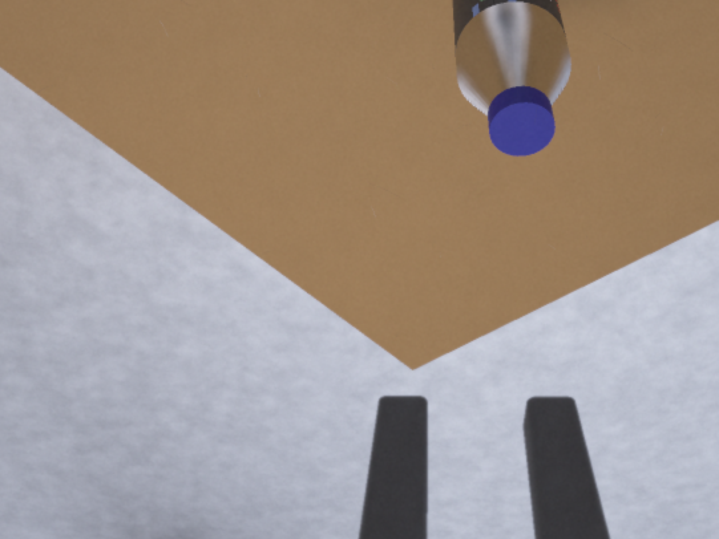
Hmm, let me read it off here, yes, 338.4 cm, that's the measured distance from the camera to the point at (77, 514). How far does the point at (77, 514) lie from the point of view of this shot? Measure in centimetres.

The point at (77, 514) sits 338.4 cm from the camera.

